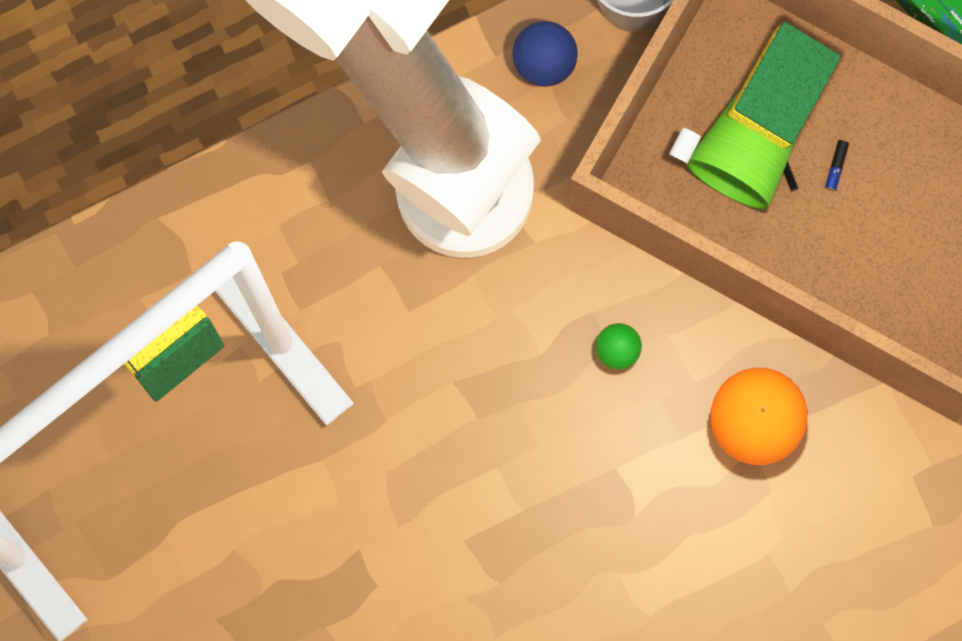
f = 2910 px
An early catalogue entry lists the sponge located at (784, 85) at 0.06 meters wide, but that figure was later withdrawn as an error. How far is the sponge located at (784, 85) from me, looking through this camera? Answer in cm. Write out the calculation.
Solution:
Physical size ≈ 5.8 cm
Endpoints: (754, 68), (814, 102)
Size in the image = sqrt((814 - 754)^2 + (102 - 68)^2) = 69 px
Depth = focal length * physical size / size in the image = 2910 * 5.8 / 69 = 244.6 cm
